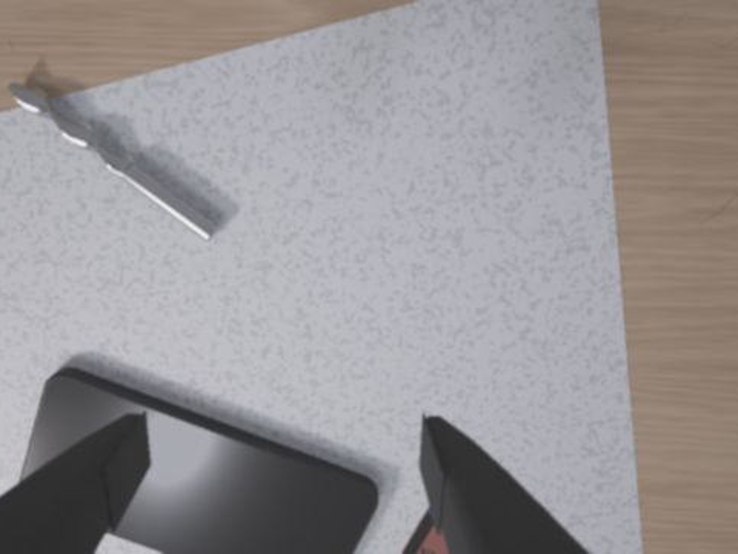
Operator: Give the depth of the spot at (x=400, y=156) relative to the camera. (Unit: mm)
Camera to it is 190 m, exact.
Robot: I think there's been a mix-up: it looks like 193 mm, not 190 m.
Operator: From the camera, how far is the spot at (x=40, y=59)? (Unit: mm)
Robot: Roughly 178 mm
